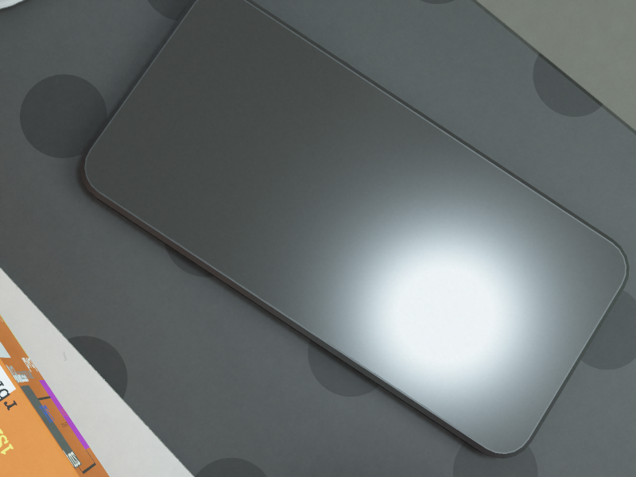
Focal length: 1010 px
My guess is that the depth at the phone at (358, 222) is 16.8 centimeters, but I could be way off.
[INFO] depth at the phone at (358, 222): 30.7 centimeters
